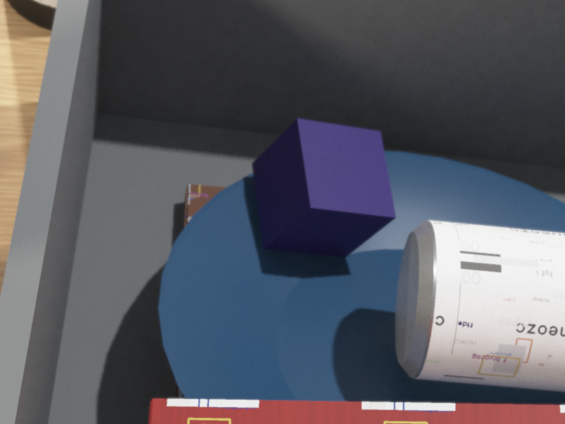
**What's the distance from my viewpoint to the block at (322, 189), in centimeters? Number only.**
47.9

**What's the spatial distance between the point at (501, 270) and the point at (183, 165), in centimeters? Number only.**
17.1

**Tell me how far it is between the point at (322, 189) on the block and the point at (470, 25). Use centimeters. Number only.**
9.5

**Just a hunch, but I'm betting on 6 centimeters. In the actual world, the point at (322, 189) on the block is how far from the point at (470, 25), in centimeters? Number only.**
9.5

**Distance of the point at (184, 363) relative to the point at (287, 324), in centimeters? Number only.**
5.4

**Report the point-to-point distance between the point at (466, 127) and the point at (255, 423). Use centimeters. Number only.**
22.8

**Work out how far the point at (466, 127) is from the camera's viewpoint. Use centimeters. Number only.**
56.7

